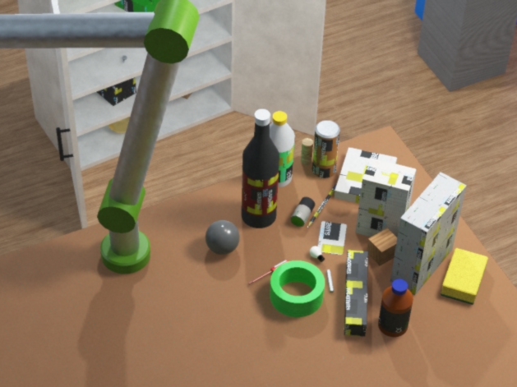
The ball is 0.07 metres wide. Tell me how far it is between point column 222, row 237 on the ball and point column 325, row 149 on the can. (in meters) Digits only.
0.32
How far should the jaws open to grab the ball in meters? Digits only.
0.07
